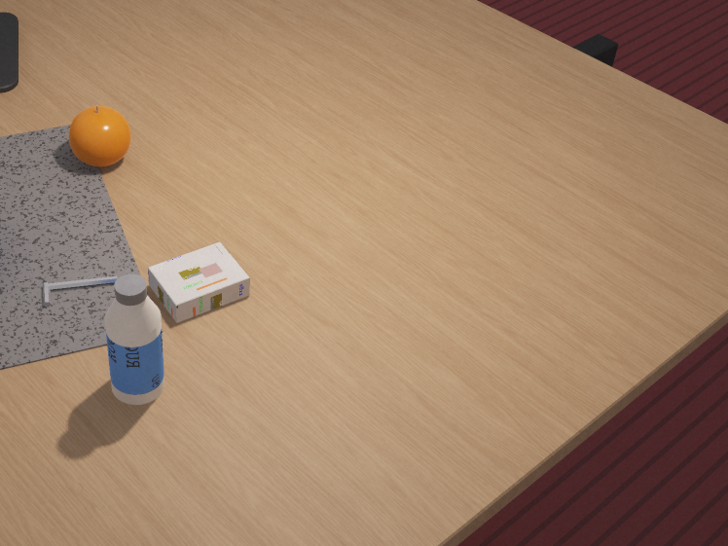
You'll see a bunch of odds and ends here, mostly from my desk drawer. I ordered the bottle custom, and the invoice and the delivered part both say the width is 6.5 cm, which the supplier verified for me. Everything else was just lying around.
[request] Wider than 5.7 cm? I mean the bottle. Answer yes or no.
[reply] Yes.
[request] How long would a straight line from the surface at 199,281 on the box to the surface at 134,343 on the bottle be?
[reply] 21.7 cm.
